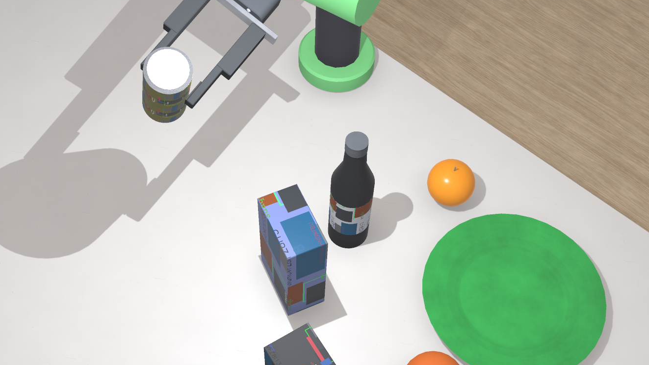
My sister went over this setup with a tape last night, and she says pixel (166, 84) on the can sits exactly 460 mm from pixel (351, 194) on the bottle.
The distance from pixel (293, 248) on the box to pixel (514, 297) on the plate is 489 mm.
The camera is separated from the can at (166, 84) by 1284 mm.
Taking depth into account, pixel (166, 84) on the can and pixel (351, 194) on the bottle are 460 mm apart.
